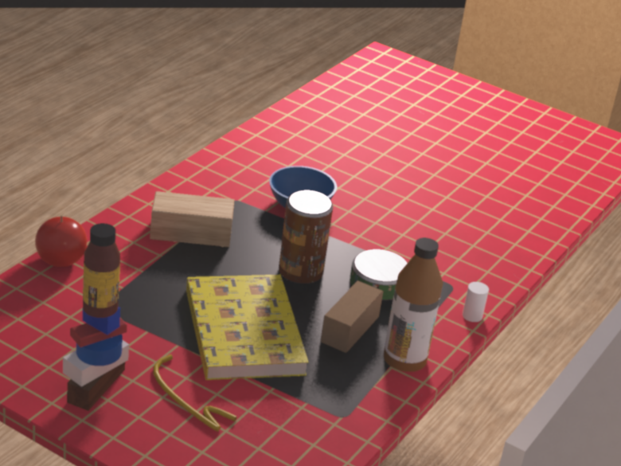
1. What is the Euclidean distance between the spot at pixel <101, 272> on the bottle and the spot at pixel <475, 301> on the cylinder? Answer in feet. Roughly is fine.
2
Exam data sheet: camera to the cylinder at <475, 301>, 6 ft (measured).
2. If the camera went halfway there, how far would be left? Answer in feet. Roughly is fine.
3
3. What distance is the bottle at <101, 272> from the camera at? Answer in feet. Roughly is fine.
5
